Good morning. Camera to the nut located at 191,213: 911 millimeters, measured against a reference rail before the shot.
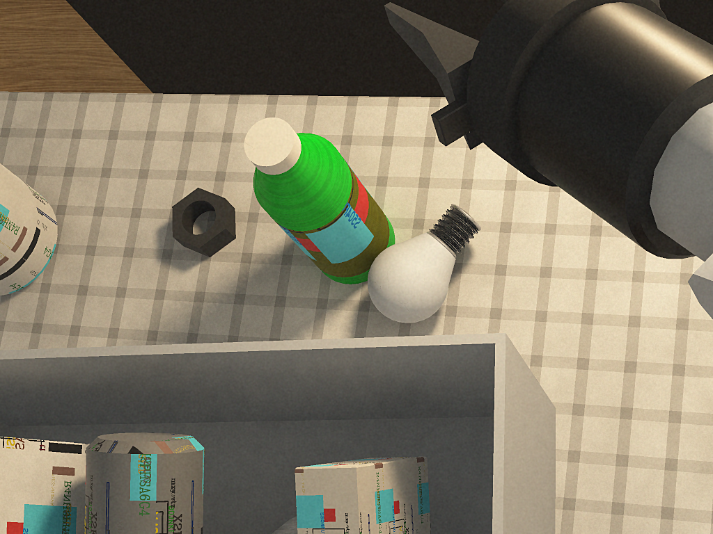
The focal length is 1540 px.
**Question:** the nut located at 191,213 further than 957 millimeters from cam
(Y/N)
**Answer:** N

